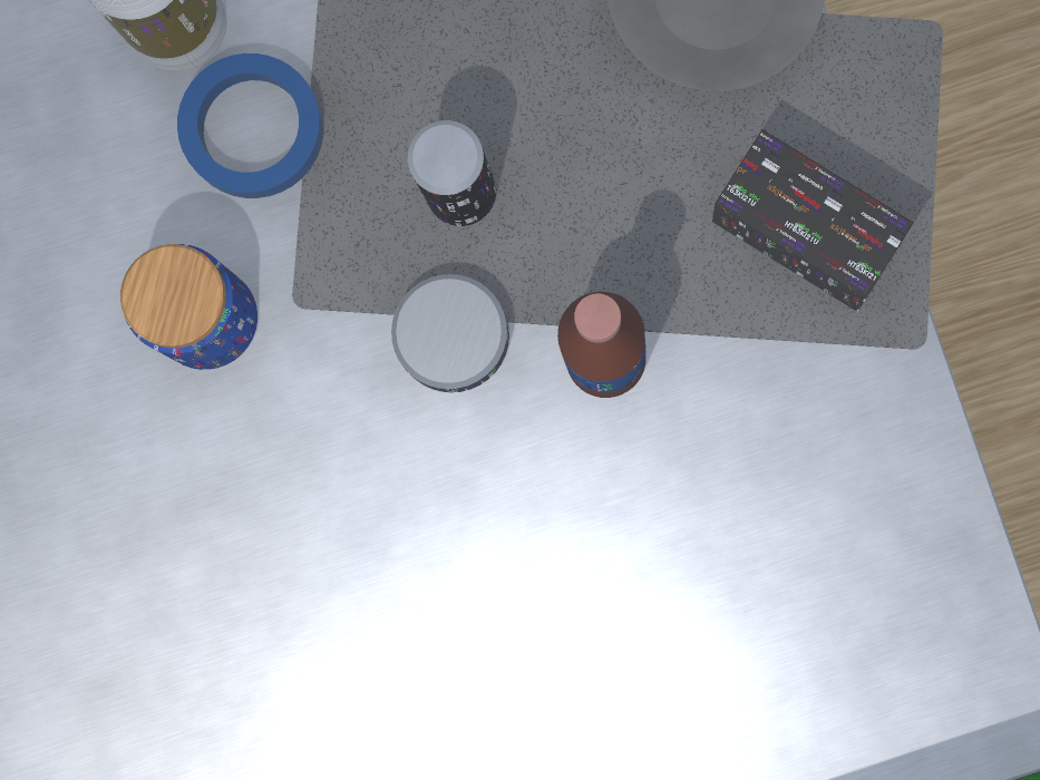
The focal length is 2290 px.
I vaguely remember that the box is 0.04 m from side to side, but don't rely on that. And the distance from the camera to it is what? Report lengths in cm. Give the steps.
Real size: about 7.9 cm
Edge pixels: (782, 265), (837, 176)
Size in the image = sqrt((837 - 782)^2 + (265 - 176)^2) = 105 px
Distance from the camera = focal length * real size / size in the image = 2290 * 7.9 / 105 = 172.3 cm
